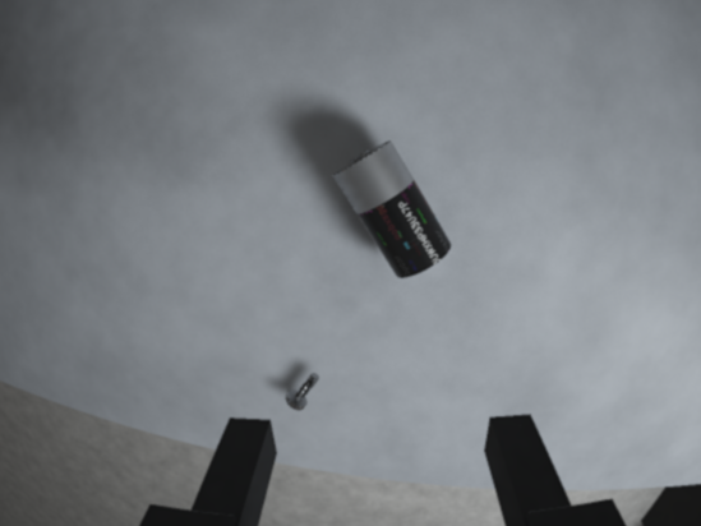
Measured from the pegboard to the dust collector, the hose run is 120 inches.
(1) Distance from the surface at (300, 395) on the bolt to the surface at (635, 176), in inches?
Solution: about 9.6 inches
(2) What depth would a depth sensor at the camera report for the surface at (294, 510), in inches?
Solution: about 54.3 inches
